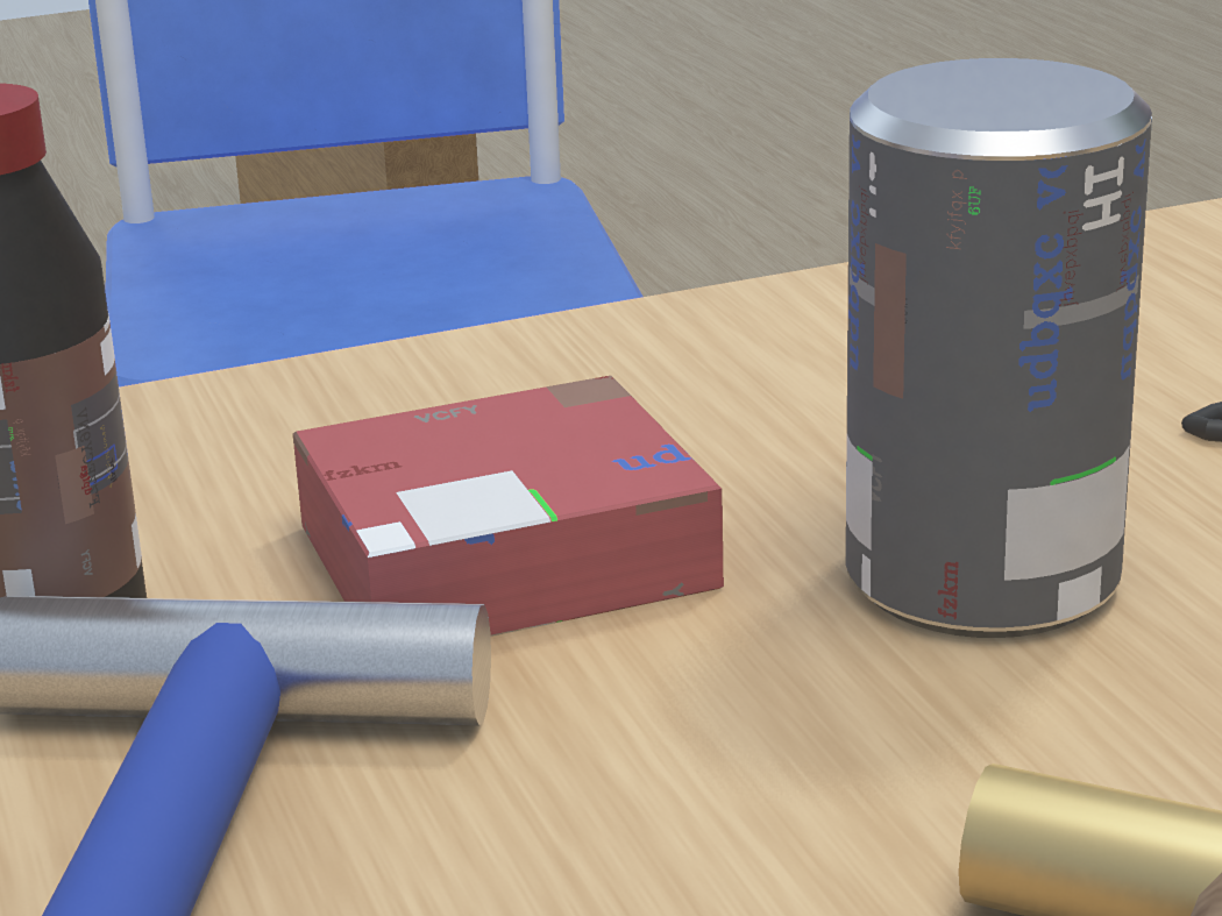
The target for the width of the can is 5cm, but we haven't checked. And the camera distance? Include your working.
Physical span ~ 6.4 cm
Edge pixels: (847, 344), (1136, 350)
Span in pixels = sqrt((1136 - 847)**2 + (350 - 344)**2) = 289 px
Focal length ~ 2310 px
Distance = focal length * physical span / span in pixels = 2310 * 6.4 / 289 = 51.2 cm
